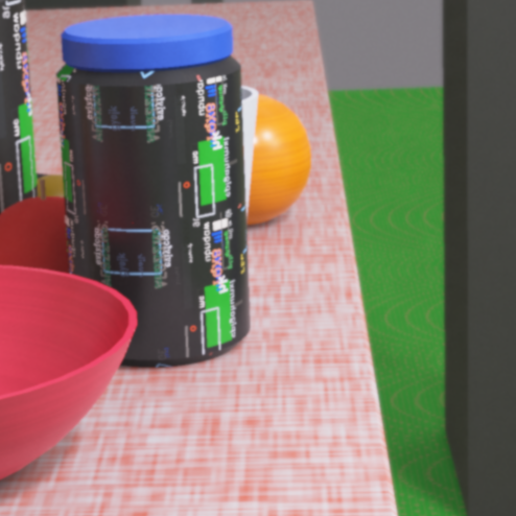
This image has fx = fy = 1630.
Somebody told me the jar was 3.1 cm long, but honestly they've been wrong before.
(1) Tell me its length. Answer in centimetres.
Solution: 16.2 cm
